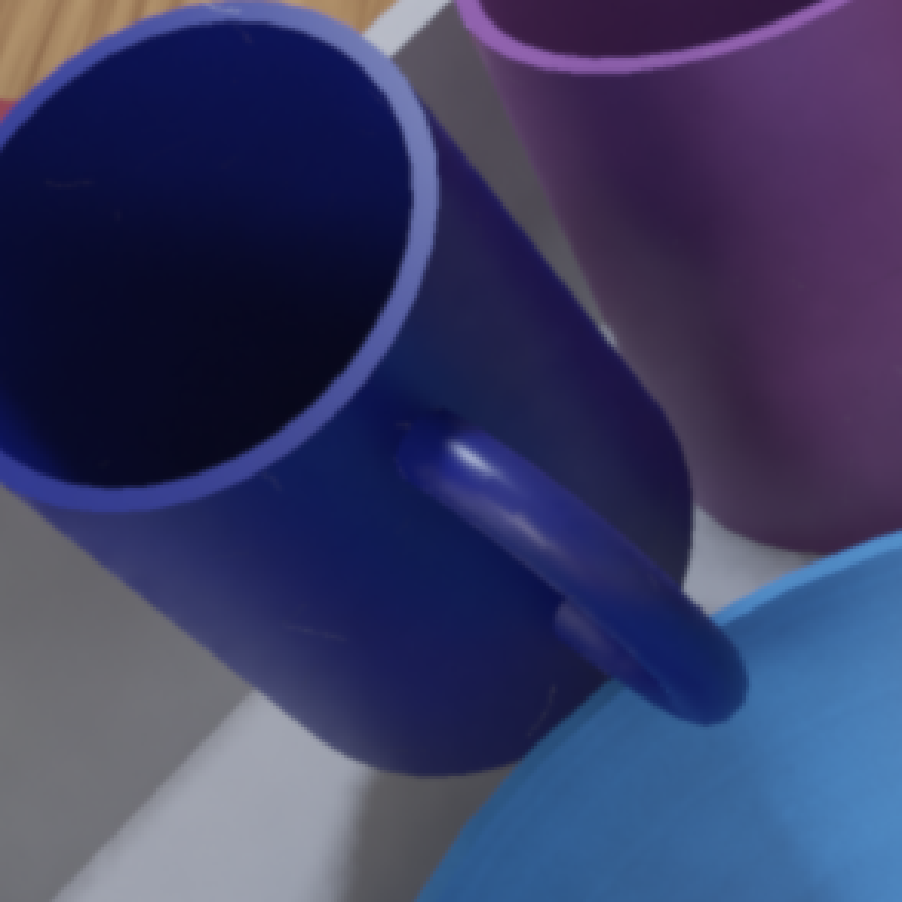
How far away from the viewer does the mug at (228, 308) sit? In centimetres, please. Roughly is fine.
45 centimetres.

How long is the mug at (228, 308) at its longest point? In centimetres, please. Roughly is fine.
11 centimetres.

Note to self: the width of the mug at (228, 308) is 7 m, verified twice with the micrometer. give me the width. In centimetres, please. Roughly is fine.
7 m can't be right. It looks like about 7 centimetres.

